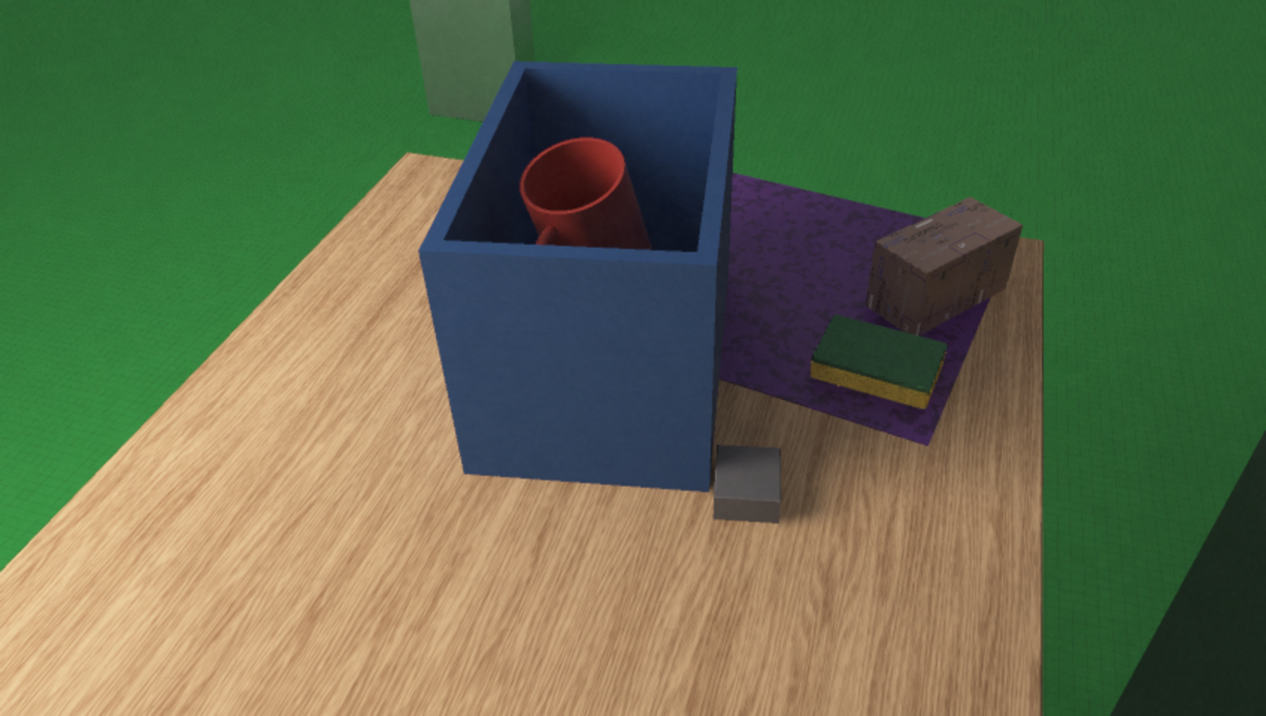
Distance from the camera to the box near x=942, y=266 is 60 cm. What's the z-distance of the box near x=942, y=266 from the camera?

60 cm

